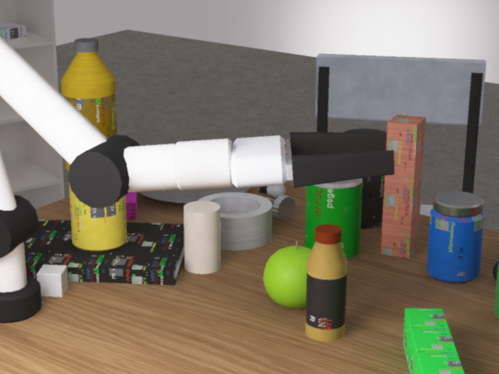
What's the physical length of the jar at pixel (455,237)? My estimate is 0.4 ft.
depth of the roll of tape 5 ft from the camera.
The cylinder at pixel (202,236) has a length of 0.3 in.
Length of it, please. Roughly 0.3 ft. The 0.3 in figure must have the wrong number or unit.
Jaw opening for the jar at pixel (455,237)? I'd put it at 0.2 ft.
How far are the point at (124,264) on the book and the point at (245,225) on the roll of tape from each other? I get 0.6 ft.
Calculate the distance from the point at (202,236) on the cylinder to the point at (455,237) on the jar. Estimated: 1 ft.
